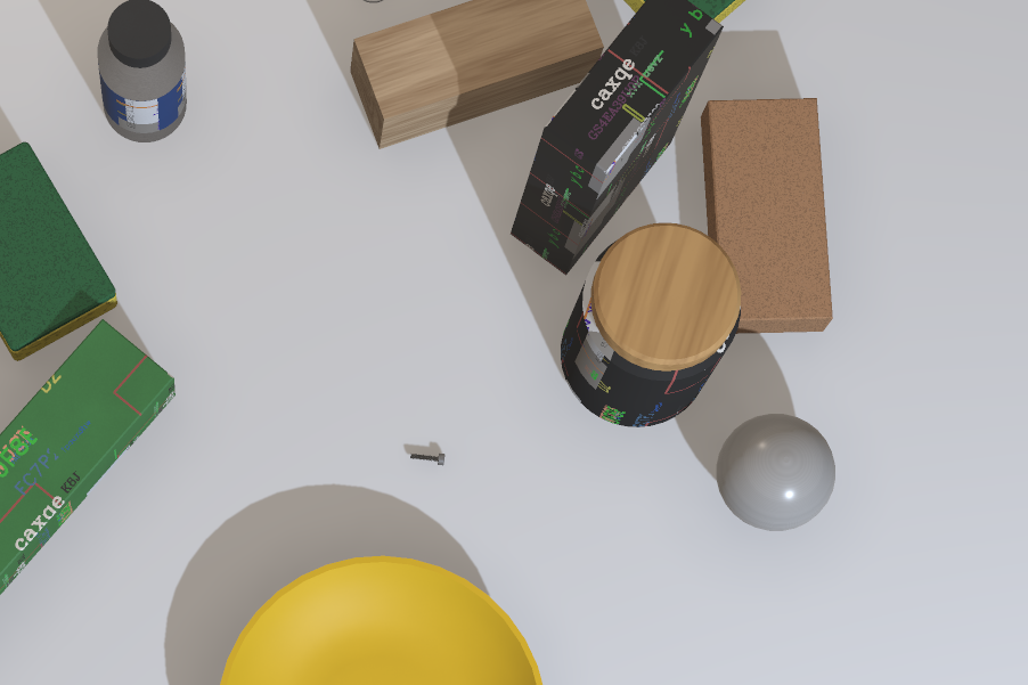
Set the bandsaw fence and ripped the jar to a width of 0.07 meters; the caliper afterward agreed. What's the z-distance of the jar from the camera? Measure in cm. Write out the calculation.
True size ≈ 7.0 cm (your figure)
Edges: (585, 282), (714, 366)
Apparent size = sqrt((714 - 585)^2 + (366 - 282)^2) = 154 px
Focal length ≈ 3020 px
Depth = focal length * true size / apparent size = 3020 * 7.0 / 154 = 137.3 cm
